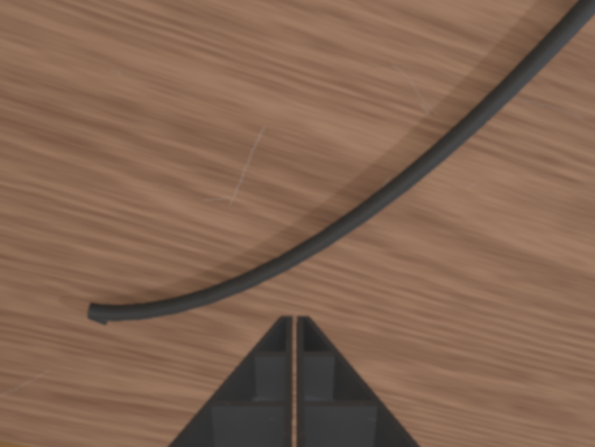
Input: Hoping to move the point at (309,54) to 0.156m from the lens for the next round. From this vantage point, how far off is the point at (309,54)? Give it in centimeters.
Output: 19.4
